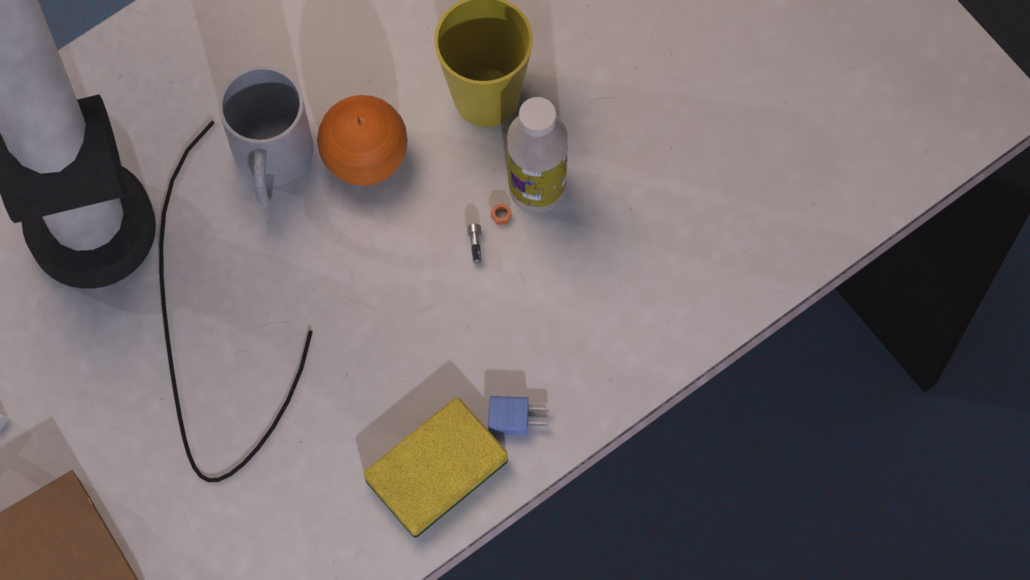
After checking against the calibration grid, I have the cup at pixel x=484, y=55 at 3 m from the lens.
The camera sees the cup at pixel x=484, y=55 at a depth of 3 m.
